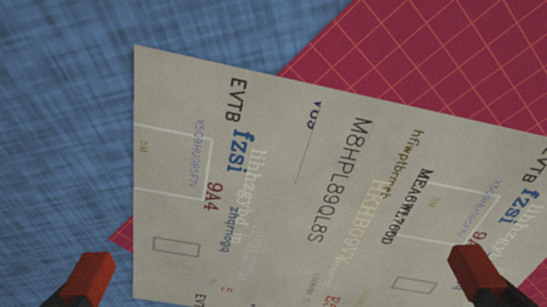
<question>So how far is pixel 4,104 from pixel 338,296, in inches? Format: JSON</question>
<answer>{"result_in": 10}</answer>
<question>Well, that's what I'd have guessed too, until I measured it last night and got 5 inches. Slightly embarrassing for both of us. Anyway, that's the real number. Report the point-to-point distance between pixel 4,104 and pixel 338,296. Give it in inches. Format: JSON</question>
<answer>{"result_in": 5}</answer>
